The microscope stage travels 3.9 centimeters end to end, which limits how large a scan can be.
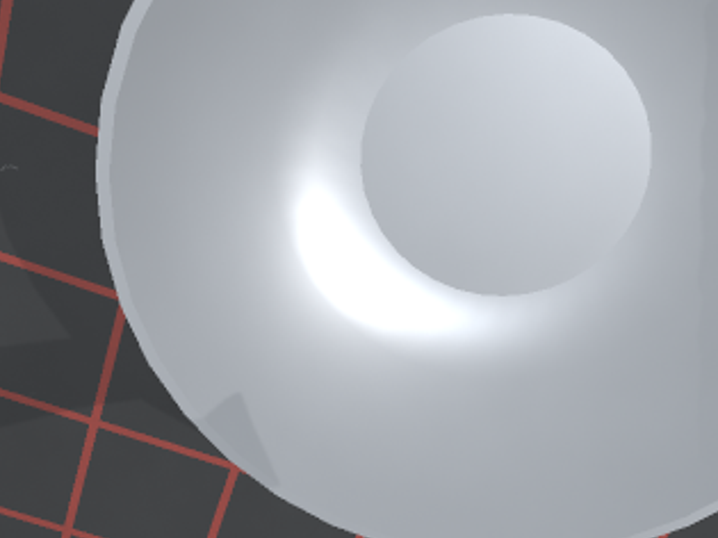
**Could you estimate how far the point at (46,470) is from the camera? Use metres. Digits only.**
0.317

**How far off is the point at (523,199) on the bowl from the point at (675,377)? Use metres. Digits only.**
0.064

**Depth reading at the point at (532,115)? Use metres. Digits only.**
0.251

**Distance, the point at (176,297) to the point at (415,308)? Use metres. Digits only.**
0.071

